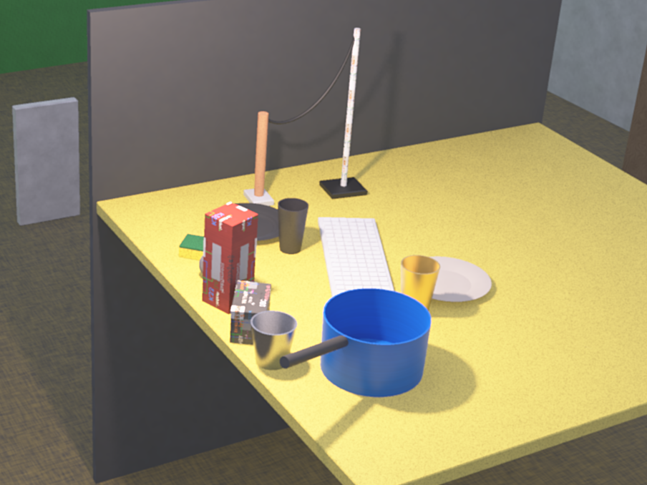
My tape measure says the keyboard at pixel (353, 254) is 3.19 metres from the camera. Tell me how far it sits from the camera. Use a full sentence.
The camera is separated from the keyboard at pixel (353, 254) by 3.19 metres.
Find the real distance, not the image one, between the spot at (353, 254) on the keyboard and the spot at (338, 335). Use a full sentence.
The direct distance between the spot at (353, 254) on the keyboard and the spot at (338, 335) works out to 0.57 metres.
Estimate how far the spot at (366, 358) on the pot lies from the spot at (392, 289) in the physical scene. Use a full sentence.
Going straight from the spot at (366, 358) on the pot to the spot at (392, 289) covers 0.44 metres.
